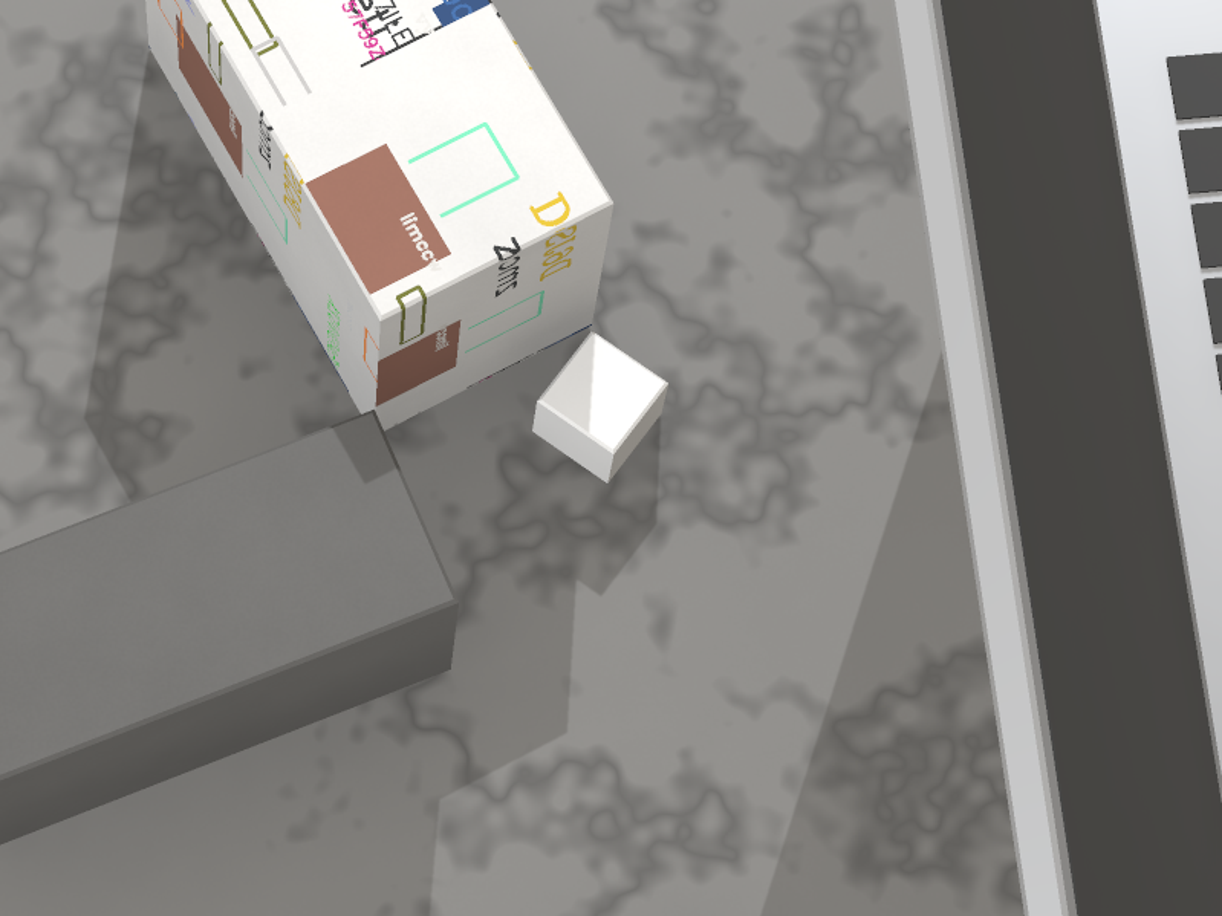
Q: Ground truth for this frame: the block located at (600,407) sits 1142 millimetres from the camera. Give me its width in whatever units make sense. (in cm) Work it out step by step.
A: Distance from the camera ≈ 114.2 cm (from the question)
Opposite edges: (557, 376), (641, 436)
Apparent size = √((641 - 557)² + (436 - 376)²) = 103 px
Focal length ≈ 4420 px
Physical size = distance from the camera × apparent size / focal length = 114.2 × 103 / 4420 = 2.7 cm
